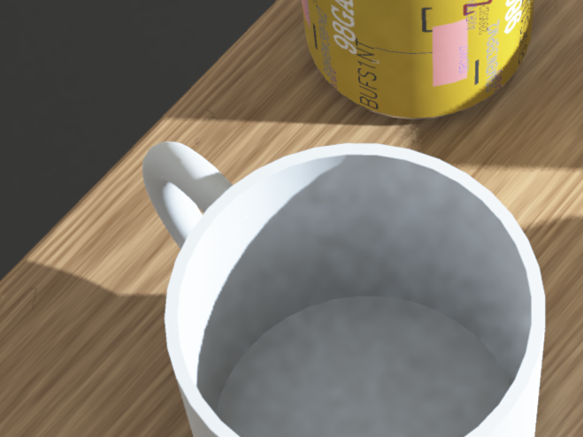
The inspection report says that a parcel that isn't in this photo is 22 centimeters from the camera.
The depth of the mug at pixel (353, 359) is 54 centimeters.
